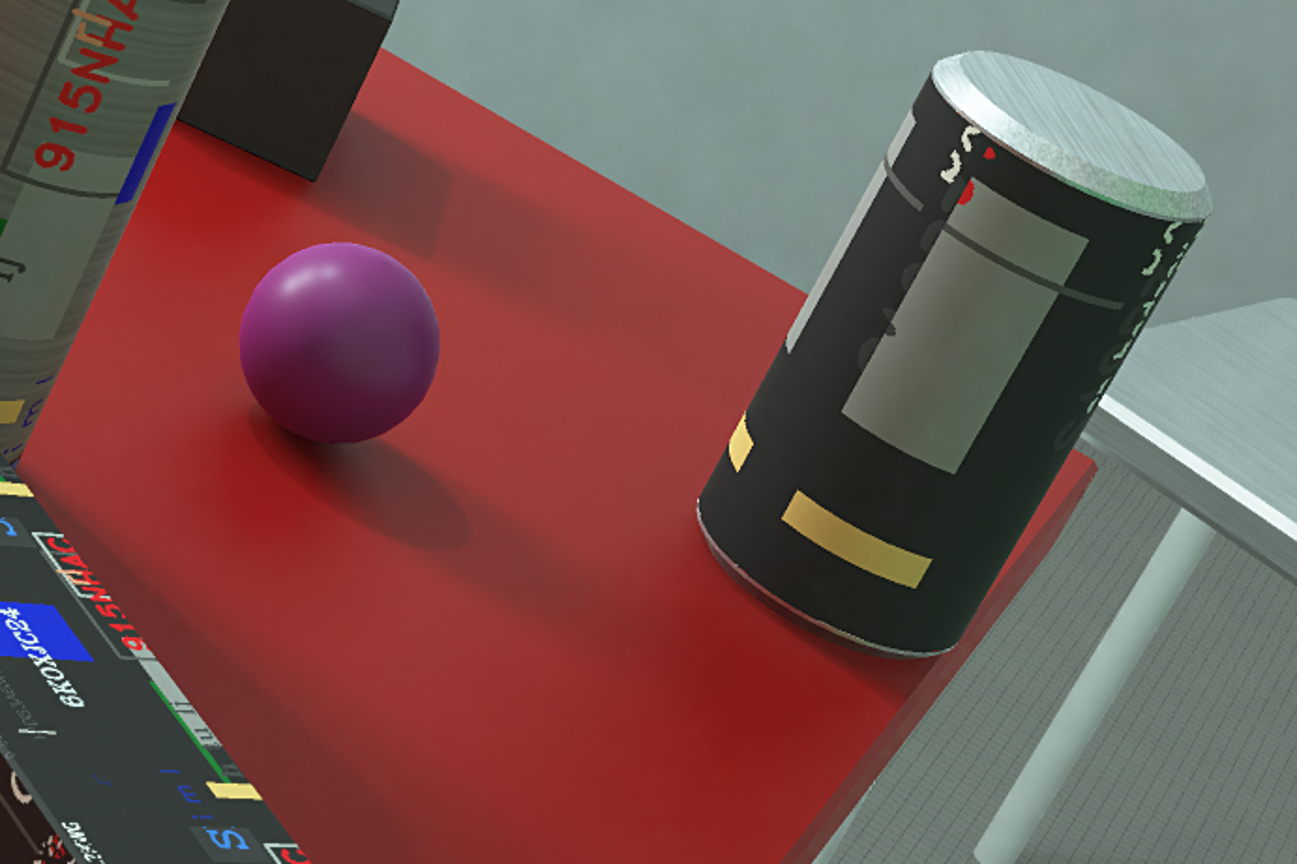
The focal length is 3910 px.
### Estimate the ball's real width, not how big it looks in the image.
1.6 inches

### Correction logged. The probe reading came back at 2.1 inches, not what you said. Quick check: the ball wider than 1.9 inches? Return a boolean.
true

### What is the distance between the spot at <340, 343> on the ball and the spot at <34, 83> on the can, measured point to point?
6.8 inches

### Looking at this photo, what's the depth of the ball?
40.9 inches

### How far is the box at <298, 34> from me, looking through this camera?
48.2 inches

